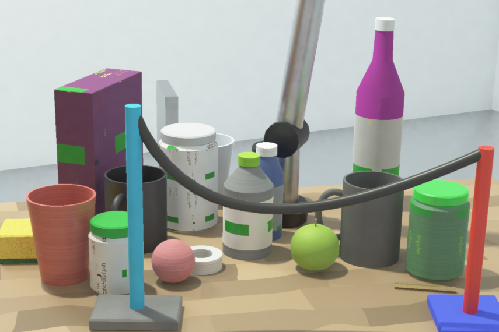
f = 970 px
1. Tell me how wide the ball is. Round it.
Probably around 5 centimeters.
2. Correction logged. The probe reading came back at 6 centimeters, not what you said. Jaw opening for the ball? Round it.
6 centimeters wide.
